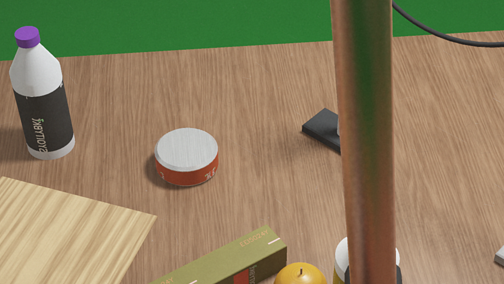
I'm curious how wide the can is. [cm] 8.3 cm
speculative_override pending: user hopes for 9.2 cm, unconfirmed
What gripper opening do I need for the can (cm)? 8.3 cm
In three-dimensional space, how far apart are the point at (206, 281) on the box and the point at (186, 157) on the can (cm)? 21.7 cm
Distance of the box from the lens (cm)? 103.1 cm
